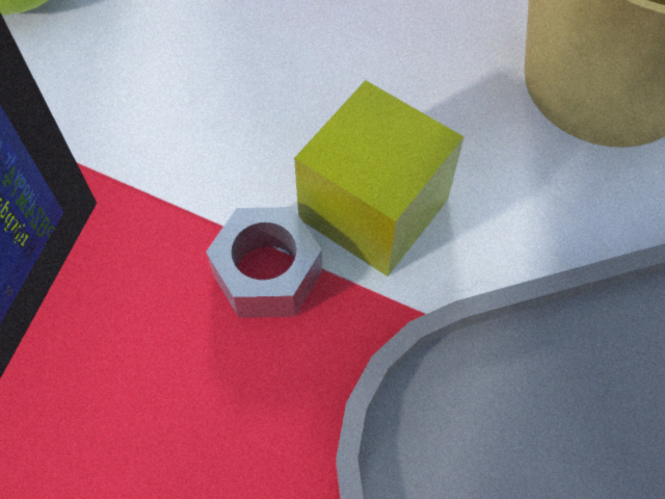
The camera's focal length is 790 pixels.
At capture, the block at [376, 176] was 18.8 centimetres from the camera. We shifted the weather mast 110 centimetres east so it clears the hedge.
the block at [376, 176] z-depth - 18.8 centimetres.
